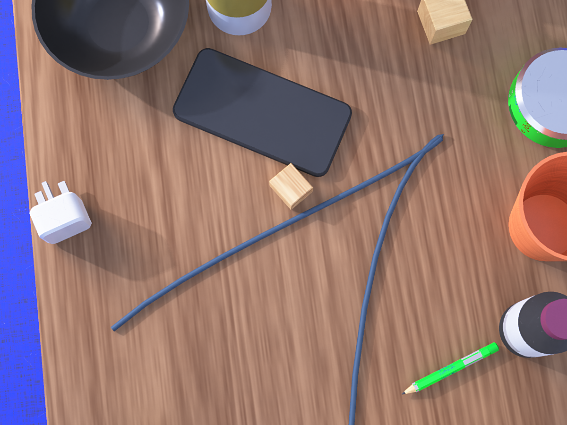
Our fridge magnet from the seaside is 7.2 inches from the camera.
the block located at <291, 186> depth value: 30.9 inches.
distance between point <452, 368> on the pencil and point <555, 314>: 4.8 inches.
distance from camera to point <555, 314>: 26.5 inches.
